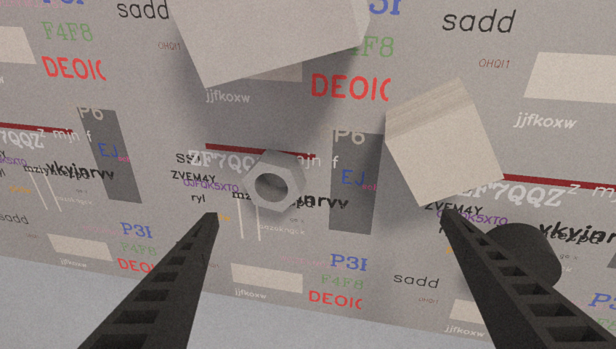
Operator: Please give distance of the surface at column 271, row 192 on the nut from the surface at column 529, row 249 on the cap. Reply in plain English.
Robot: Looks like 15 cm.
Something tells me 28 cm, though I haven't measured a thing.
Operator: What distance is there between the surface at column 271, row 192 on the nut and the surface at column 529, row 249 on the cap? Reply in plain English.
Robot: Around 15 cm, point to point.
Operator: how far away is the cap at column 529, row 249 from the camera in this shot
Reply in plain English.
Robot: The camera is 19.1 cm from the cap at column 529, row 249.
